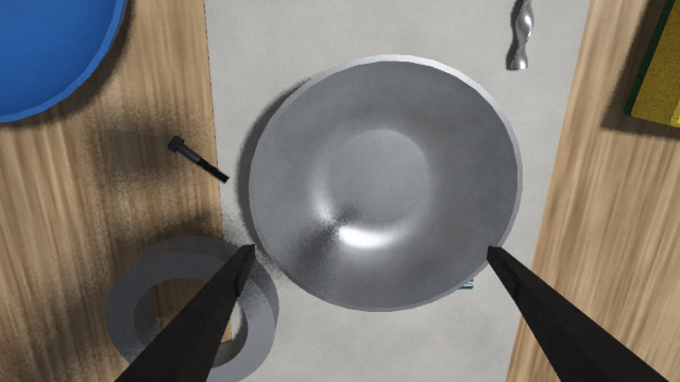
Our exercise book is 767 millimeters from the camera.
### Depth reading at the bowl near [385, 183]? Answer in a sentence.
I'd say 256 millimeters.

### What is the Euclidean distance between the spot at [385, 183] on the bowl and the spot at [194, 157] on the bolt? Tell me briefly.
approx 120 millimeters

